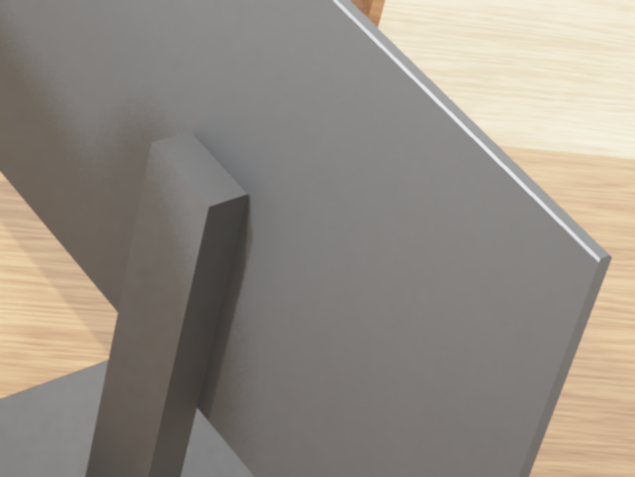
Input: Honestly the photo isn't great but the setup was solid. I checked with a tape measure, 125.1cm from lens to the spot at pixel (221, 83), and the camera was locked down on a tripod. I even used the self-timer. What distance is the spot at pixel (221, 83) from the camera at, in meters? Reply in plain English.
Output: 1.251 metres from the camera.
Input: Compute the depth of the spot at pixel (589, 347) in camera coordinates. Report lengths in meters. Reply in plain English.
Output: Depth: 1.644 metres.
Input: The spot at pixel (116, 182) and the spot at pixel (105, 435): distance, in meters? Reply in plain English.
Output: Straight line: 0.154 metres.
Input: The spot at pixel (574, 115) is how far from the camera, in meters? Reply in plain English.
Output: The camera is 3.266 metres from the spot at pixel (574, 115).
